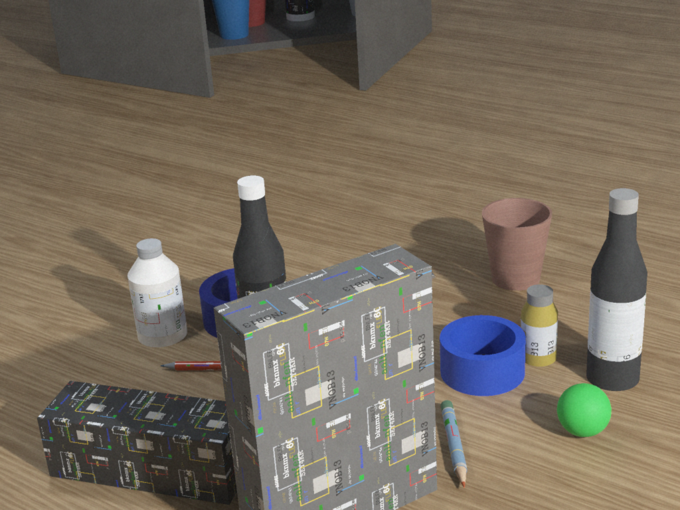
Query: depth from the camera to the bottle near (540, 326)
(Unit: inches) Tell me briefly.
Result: Around 52 inches.
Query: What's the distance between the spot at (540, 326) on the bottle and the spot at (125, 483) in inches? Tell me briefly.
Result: Approximately 20 inches.
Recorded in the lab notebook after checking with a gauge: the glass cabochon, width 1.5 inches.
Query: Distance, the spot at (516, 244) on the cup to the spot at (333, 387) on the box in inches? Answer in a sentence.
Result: I'd say 20 inches.
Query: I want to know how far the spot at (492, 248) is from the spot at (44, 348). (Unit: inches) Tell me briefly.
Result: About 23 inches.
